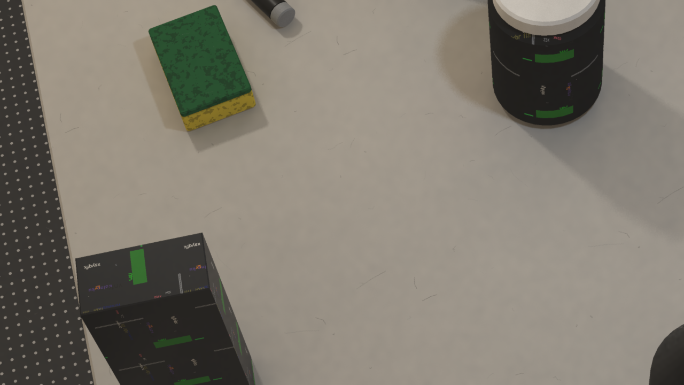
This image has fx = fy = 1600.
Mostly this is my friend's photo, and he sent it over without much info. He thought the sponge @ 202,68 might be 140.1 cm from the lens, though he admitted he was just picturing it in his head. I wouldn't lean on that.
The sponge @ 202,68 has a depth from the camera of 121.6 cm.
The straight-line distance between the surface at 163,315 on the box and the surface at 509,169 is 32.5 cm.
